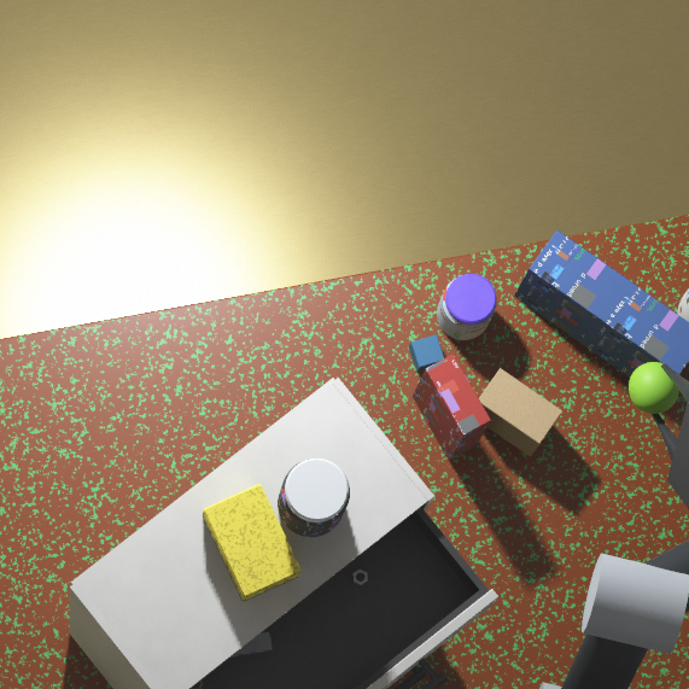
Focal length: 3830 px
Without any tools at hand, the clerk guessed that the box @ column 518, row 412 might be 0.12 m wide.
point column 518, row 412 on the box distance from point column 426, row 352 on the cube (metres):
0.15
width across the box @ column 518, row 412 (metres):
0.09
